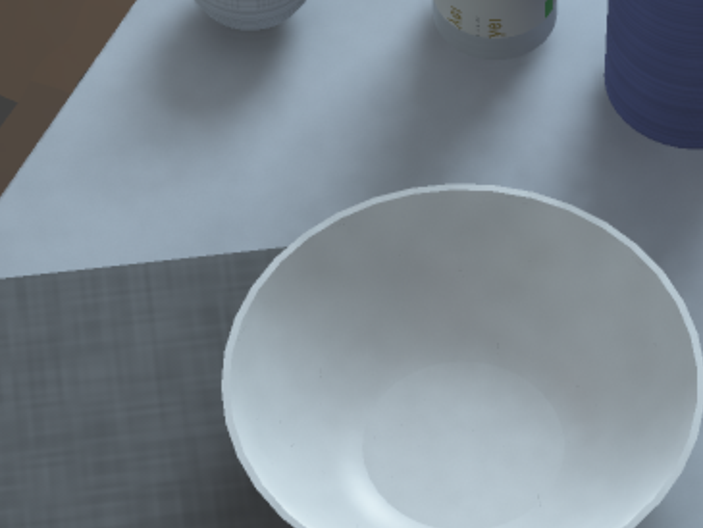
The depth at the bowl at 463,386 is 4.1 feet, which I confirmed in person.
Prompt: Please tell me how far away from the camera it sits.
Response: 4.1 feet

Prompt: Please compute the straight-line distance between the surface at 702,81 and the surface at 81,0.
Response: 3.3 feet

